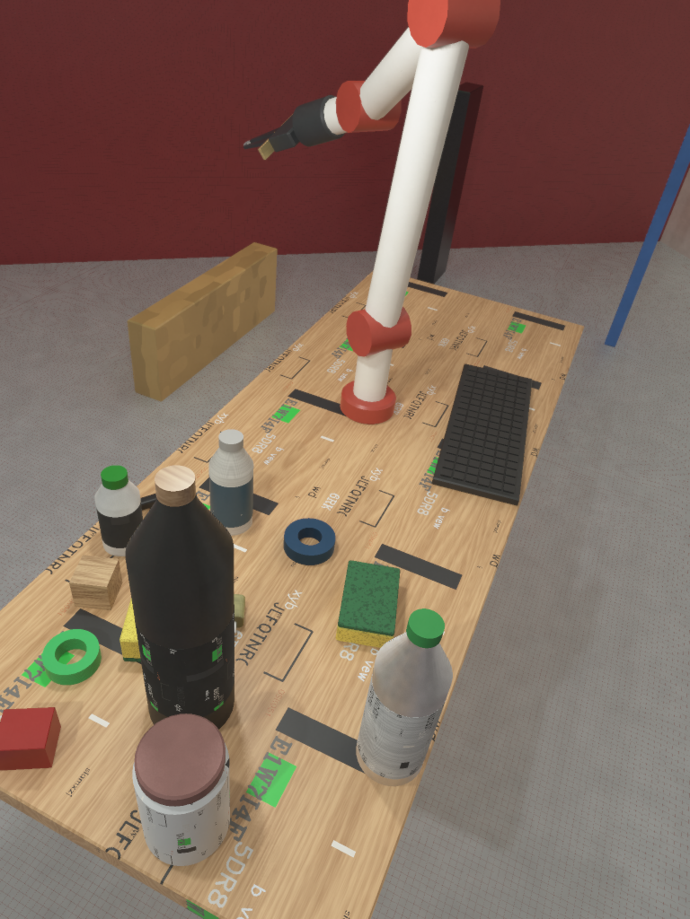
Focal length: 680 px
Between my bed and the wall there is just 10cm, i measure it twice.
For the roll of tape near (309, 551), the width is 6.5cm.
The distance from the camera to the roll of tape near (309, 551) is 86.4cm.
